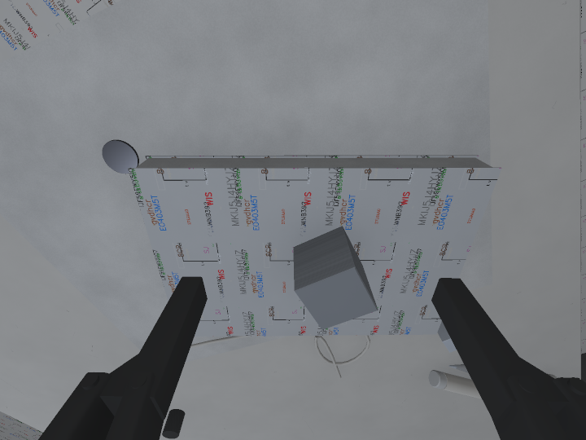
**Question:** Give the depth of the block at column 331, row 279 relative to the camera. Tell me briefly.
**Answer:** Roughly 0.164 metres from the viewpoint.

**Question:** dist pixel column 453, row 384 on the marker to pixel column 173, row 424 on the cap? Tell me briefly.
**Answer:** About 0.339 metres apart.

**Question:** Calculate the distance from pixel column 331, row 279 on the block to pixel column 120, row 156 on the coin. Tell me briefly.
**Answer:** roughly 0.165 metres

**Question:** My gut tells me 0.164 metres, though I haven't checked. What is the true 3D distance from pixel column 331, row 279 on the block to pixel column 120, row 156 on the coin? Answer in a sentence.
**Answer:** The distance is about 0.165 metres.

